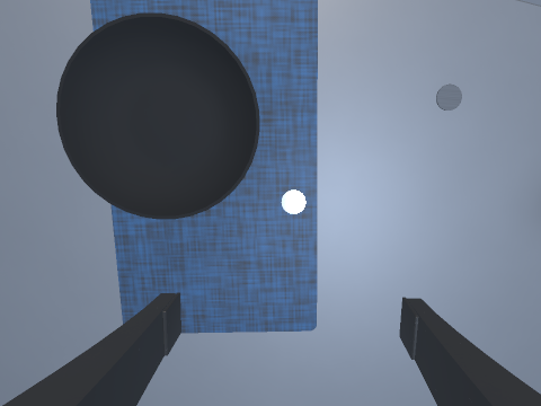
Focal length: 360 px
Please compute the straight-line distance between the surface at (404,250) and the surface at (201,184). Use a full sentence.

A straight line from the surface at (404,250) to the surface at (201,184) would be 216 millimeters long.

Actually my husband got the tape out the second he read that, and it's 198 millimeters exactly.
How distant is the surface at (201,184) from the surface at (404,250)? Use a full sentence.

Going straight from the surface at (404,250) to the surface at (201,184) covers 198 millimeters.

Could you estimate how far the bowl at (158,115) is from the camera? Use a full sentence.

The bowl at (158,115) sits 321 millimeters from the camera.

